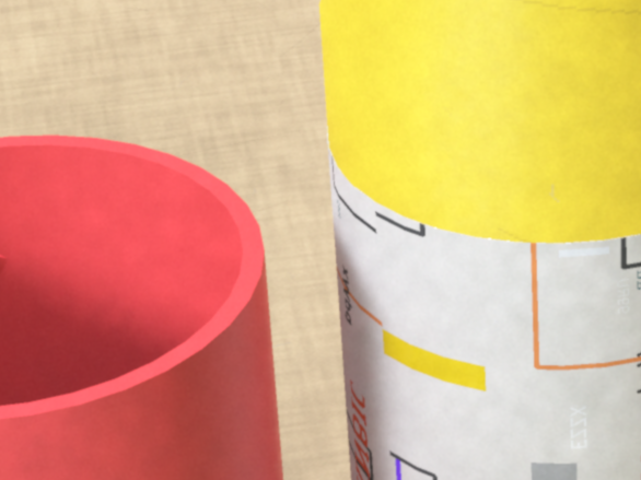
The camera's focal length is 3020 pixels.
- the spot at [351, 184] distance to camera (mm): 427
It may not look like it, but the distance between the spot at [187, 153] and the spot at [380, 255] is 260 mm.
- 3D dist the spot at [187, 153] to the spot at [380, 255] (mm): 260
